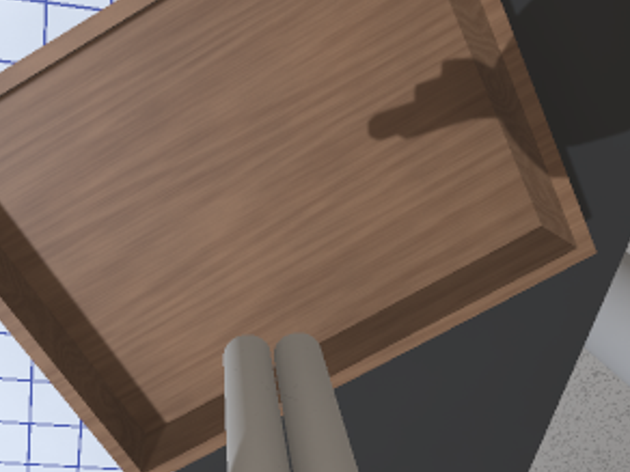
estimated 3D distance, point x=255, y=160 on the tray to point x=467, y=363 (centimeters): 15
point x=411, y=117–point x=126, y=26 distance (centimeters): 12
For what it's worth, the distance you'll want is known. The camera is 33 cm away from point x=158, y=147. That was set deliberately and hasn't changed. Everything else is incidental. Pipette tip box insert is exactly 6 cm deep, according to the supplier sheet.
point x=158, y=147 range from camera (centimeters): 33
